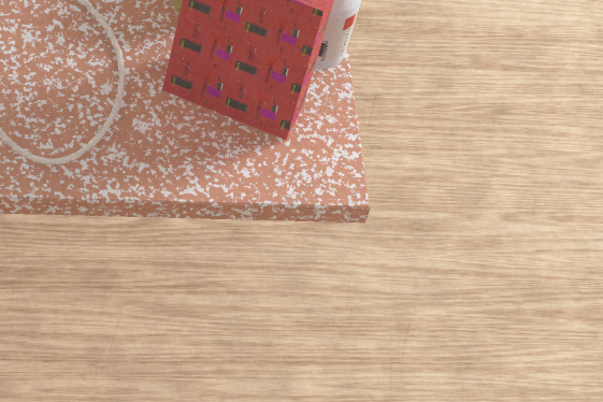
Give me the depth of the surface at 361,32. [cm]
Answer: 402 cm
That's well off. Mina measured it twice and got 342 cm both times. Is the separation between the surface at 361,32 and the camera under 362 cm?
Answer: Yes
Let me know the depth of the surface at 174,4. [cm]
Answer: 271 cm
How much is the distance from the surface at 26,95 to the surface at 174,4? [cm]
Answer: 18 cm
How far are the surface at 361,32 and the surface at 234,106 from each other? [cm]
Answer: 81 cm
